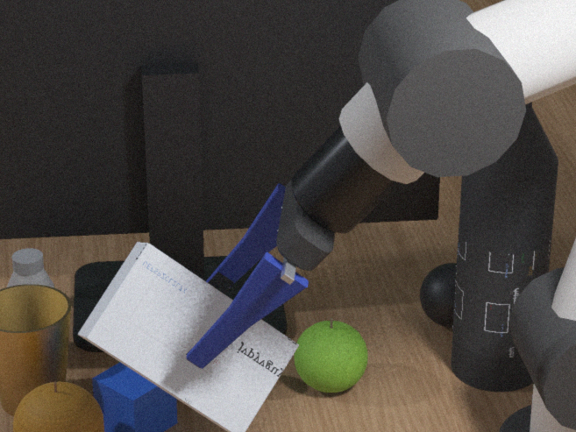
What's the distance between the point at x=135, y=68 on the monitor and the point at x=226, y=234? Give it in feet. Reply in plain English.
A string stretched from the point at x=135, y=68 on the monitor to the point at x=226, y=234 would measure 1.1 ft.
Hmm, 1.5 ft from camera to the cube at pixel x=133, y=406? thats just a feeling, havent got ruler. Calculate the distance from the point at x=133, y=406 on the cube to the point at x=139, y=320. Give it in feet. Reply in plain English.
From the point at x=133, y=406 on the cube to the point at x=139, y=320 it is 0.6 ft.
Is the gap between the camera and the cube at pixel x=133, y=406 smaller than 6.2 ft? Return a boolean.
true
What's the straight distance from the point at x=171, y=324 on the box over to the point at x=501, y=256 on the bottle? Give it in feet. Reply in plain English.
From the point at x=171, y=324 on the box to the point at x=501, y=256 on the bottle it is 1.2 ft.
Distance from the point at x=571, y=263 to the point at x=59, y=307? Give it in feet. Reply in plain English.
The 3D distance between the point at x=59, y=307 and the point at x=571, y=263 comes to 1.6 ft.
